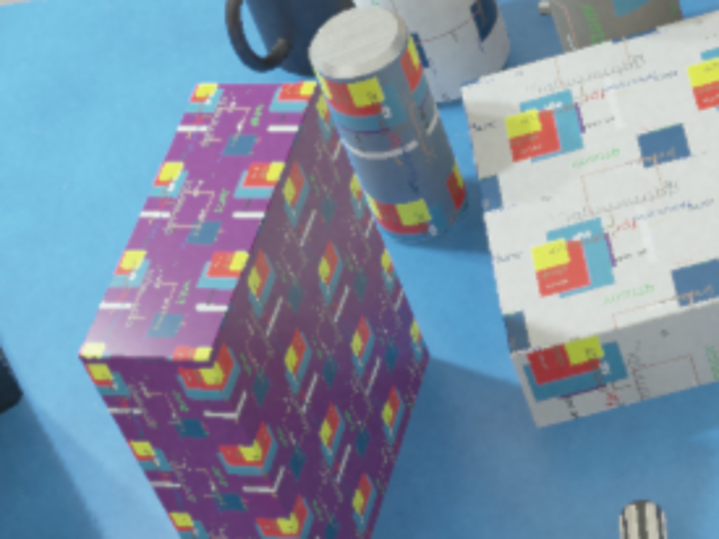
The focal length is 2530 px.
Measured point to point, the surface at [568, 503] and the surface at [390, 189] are 8 in apart.
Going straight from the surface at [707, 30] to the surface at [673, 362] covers 8 in.
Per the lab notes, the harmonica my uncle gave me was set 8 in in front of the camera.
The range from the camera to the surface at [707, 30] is 53 in.
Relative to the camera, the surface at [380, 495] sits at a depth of 50 in.
